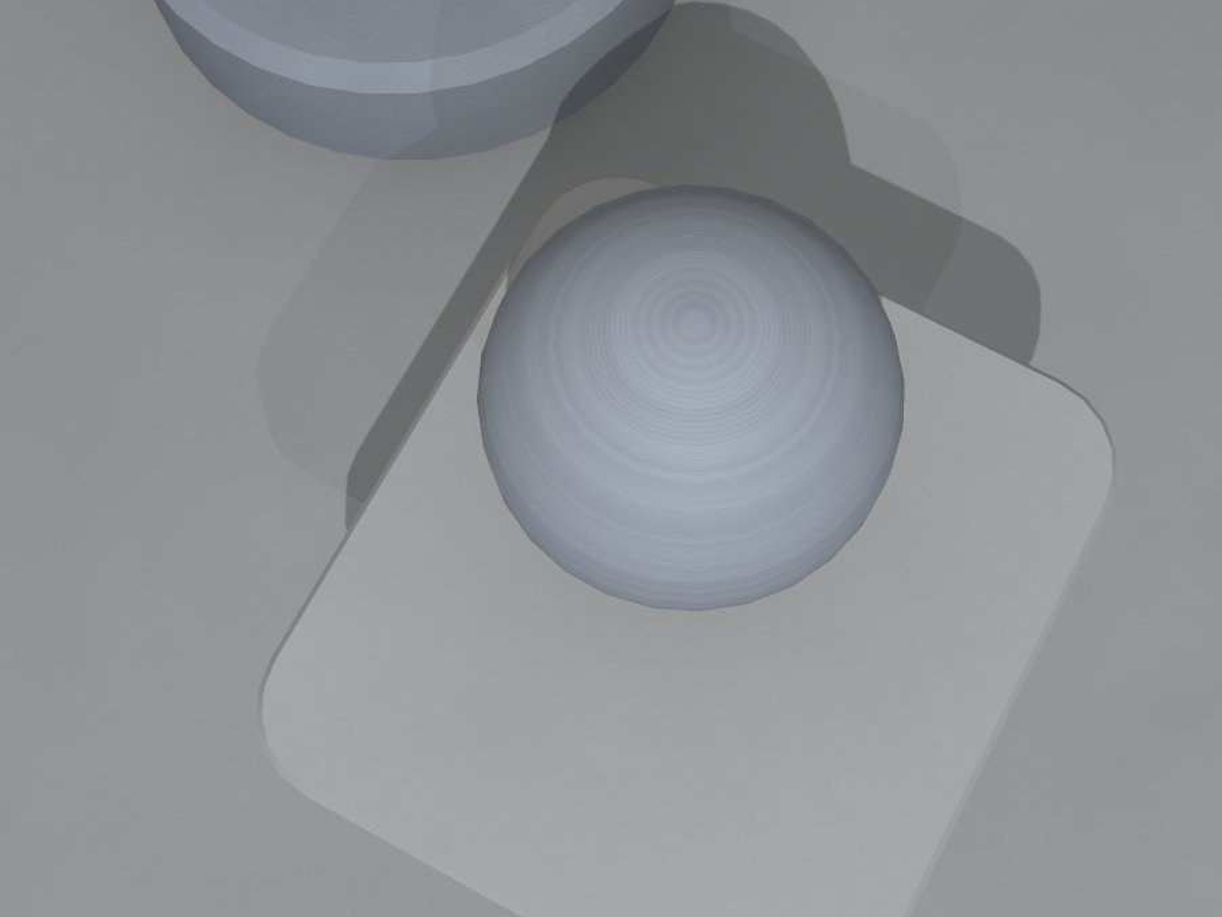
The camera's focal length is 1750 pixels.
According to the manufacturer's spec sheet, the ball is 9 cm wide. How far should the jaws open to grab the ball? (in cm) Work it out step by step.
Real size = 9.0 cm (as stated)
Answer: 9.0 cm
